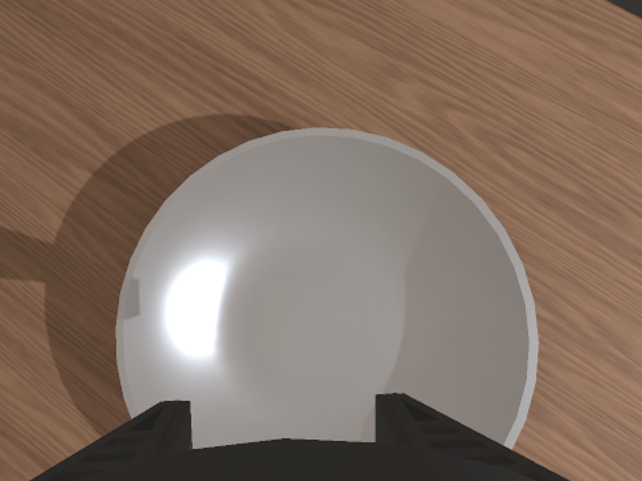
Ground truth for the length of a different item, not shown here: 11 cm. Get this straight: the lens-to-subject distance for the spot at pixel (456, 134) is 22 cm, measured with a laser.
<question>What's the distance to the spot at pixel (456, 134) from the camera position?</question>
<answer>22 cm</answer>
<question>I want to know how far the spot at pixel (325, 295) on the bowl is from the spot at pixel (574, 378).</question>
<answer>10 cm</answer>
